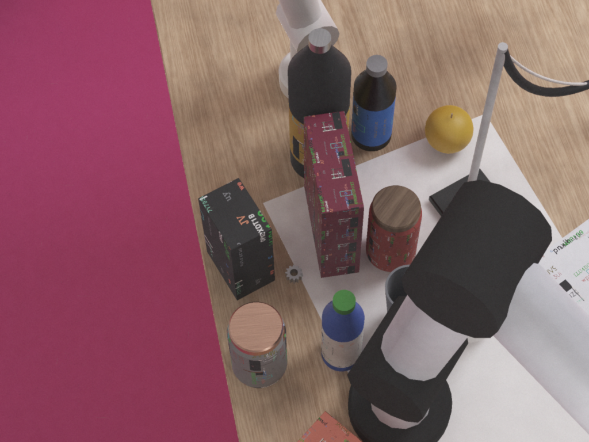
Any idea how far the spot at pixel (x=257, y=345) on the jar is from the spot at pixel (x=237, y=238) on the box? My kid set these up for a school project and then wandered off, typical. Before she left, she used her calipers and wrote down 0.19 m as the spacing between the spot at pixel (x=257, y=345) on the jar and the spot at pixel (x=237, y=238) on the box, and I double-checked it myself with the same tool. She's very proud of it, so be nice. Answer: Straight-line distance, the spot at pixel (x=257, y=345) on the jar to the spot at pixel (x=237, y=238) on the box: 0.19 m.
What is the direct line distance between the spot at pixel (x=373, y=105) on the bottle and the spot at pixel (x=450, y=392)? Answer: Taking depth into account, the spot at pixel (x=373, y=105) on the bottle and the spot at pixel (x=450, y=392) are 0.55 m apart.
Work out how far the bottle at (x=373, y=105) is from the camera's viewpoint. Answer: The depth of the bottle at (x=373, y=105) is 2.36 m.
